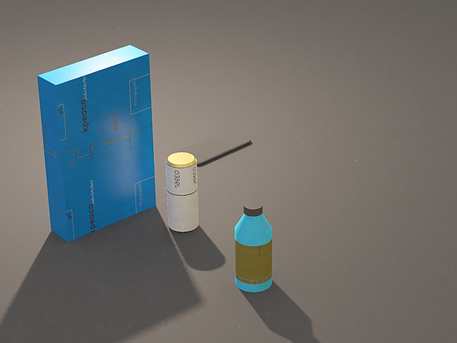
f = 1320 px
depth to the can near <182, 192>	2.24 m
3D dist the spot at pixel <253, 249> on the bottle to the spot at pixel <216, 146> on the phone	0.51 m
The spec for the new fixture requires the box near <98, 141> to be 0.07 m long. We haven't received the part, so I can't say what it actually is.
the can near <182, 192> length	0.14 m
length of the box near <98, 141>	0.3 m
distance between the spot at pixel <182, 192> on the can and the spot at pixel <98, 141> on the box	0.17 m
